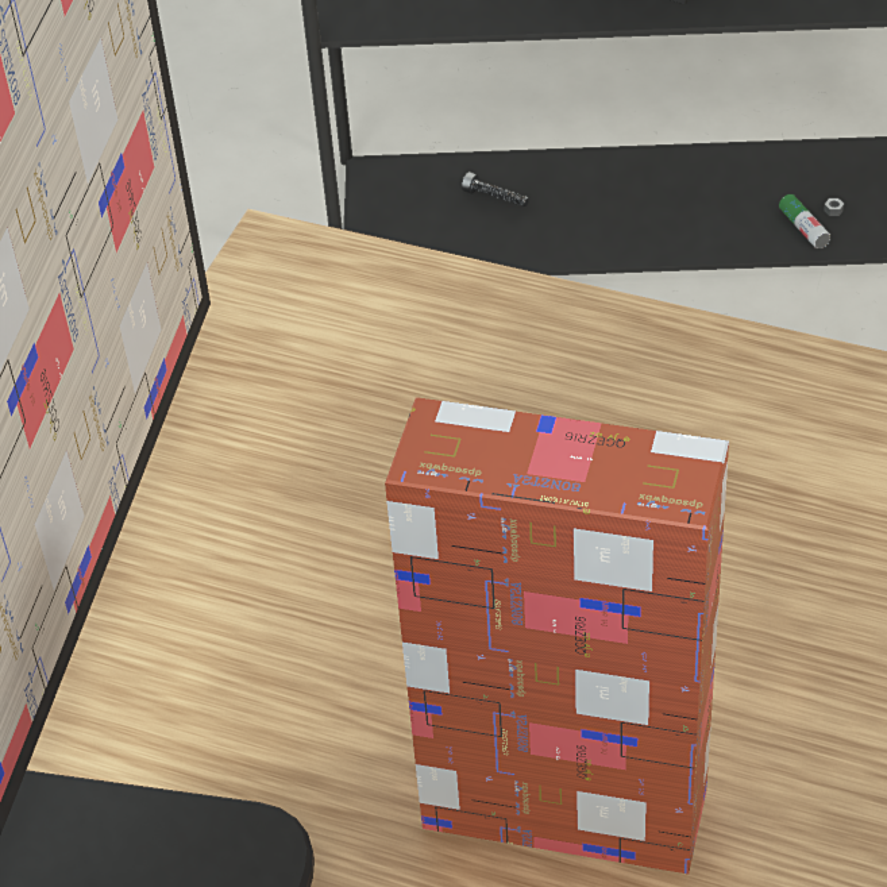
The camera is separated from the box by 70.5 cm.
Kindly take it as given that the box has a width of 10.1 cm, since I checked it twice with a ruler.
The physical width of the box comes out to 10.1 cm.
